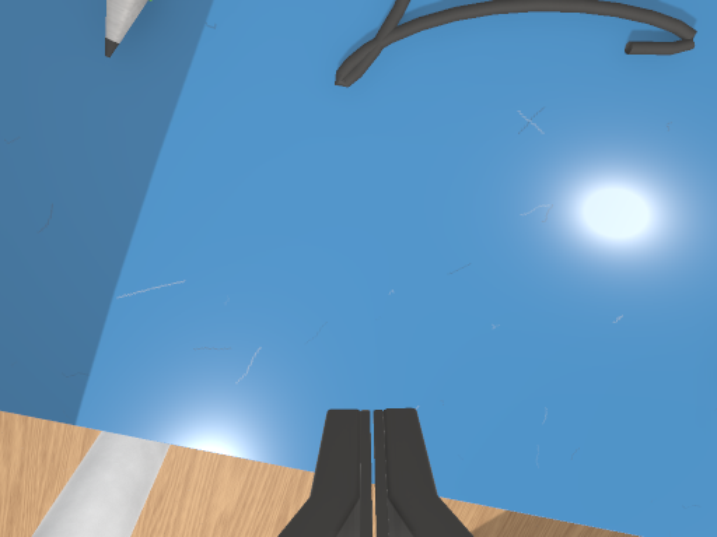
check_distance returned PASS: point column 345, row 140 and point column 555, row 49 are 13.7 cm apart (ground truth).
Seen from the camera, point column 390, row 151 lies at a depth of 29.1 cm.
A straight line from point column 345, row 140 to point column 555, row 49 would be 13.7 cm long.
